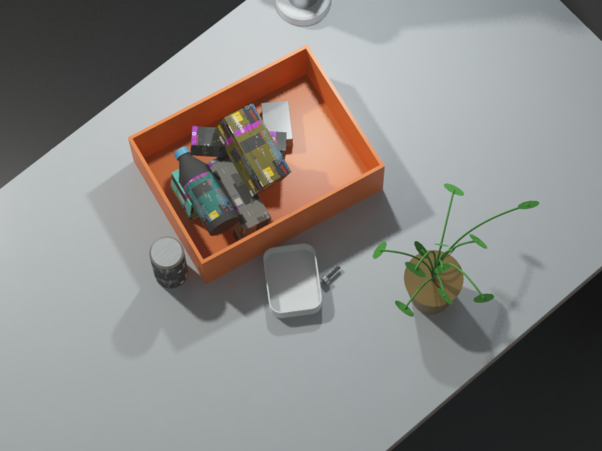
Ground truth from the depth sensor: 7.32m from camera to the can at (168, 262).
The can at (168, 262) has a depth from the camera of 7.32m.
